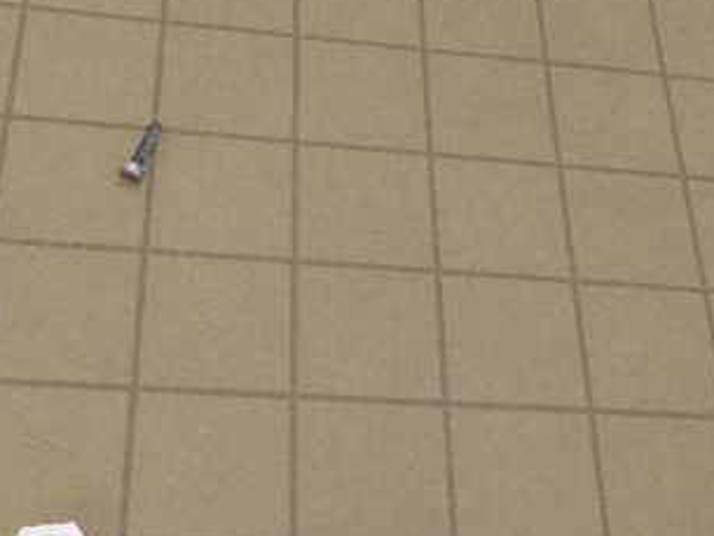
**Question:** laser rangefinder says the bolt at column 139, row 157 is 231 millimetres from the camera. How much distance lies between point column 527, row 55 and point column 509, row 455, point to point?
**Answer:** The 3D distance between point column 527, row 55 and point column 509, row 455 comes to 115 millimetres.

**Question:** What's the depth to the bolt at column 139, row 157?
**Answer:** Seen from the camera, the bolt at column 139, row 157 lies at a depth of 231 millimetres.

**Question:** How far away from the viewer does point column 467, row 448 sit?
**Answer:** Seen from the camera, point column 467, row 448 lies at a depth of 212 millimetres.

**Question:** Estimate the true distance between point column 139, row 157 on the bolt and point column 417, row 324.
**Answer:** In the real scene, point column 139, row 157 on the bolt and point column 417, row 324 are separated by 74 millimetres, point to point.

